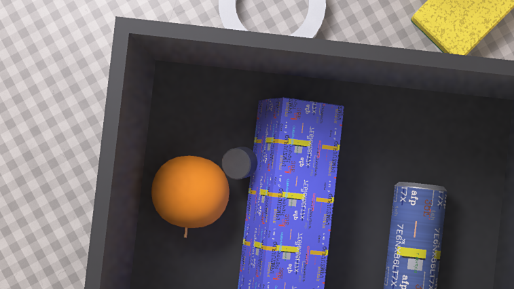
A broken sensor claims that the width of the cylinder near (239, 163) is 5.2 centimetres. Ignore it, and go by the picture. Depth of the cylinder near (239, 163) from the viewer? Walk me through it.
True span ≈ 3.5 cm
Opposite edges: (222, 167), (256, 158)
Span in pixels = √((256 − 222)² + (167 − 158)²) = 35 px
Focal length ≈ 1220 px
Distance = focal length × true span / span in pixels = 1220 × 3.5 / 35 = 122.0 cm
